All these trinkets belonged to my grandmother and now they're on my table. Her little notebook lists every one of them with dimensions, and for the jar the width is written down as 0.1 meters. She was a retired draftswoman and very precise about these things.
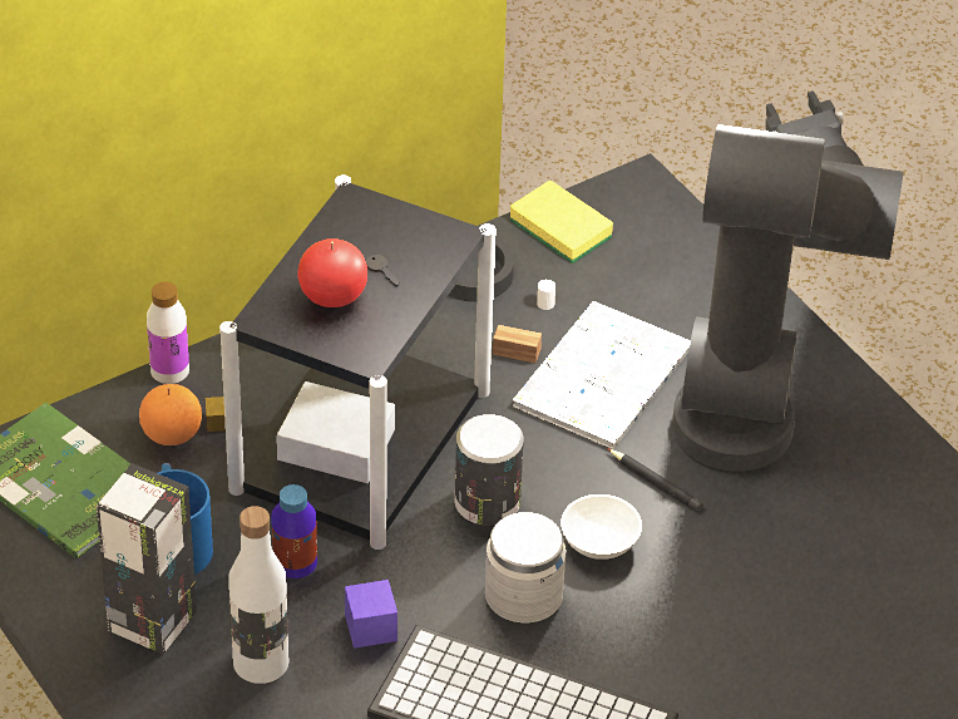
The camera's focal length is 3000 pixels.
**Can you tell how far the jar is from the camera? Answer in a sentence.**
The jar has a depth from the camera of 3.84 meters.

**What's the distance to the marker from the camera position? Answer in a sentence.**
The range from the camera to the marker is 4.07 meters.

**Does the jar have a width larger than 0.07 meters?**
Yes.

